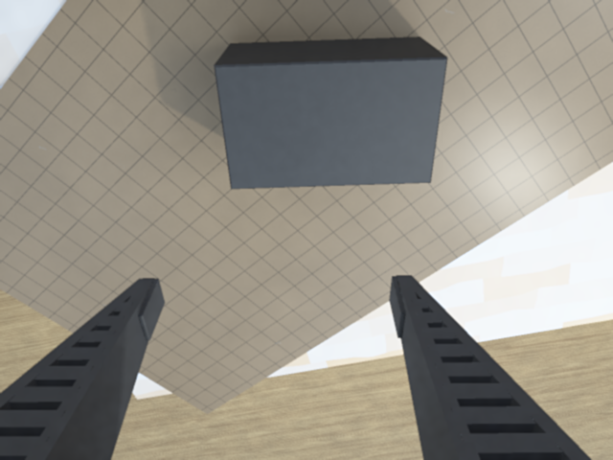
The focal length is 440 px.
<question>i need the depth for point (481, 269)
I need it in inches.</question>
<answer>12.5</answer>
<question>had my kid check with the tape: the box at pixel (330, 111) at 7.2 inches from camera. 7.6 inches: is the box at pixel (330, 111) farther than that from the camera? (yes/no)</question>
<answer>no</answer>
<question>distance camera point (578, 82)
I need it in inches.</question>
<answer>8.9</answer>
